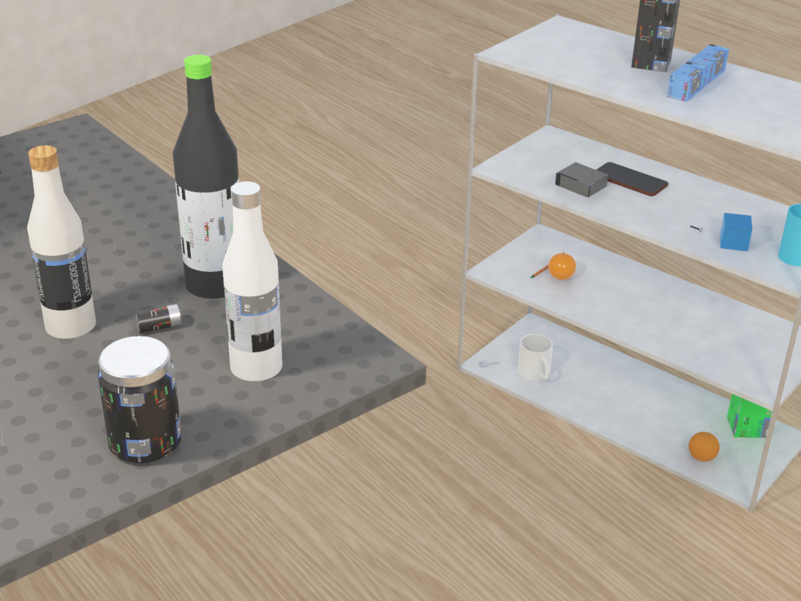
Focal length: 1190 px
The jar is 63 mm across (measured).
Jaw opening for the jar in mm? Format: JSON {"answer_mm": 63}
